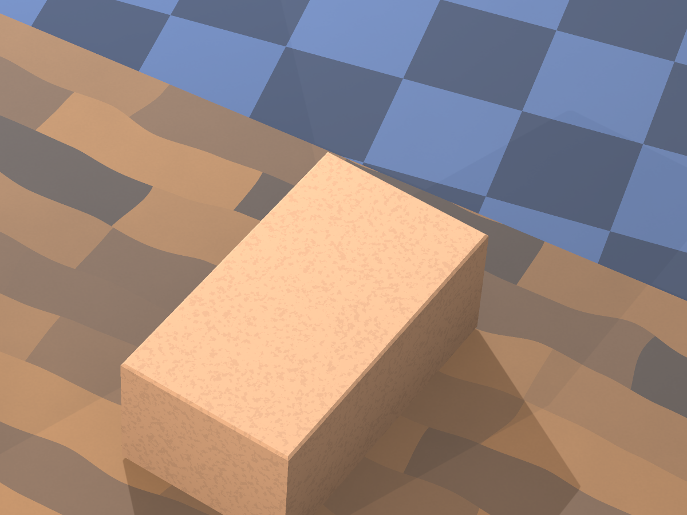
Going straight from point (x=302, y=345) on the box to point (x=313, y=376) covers 0.5 inches.
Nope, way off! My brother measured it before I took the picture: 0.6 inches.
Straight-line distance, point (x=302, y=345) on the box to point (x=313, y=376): 0.6 inches.
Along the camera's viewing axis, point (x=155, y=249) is 45.5 inches out.
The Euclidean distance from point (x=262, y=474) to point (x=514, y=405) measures 4.9 inches.
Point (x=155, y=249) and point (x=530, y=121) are 7 inches apart.
